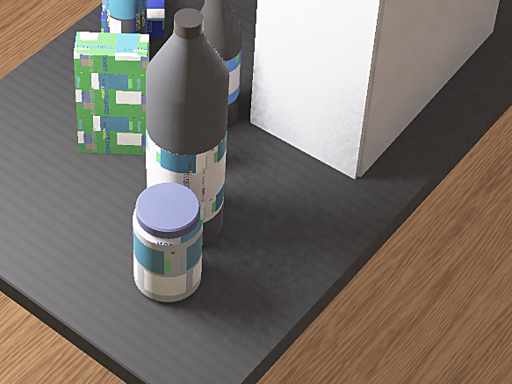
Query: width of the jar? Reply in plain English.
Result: I'd estimate 7 centimeters.
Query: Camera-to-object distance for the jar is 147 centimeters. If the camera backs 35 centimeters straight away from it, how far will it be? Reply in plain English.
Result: That would be 182 centimeters.
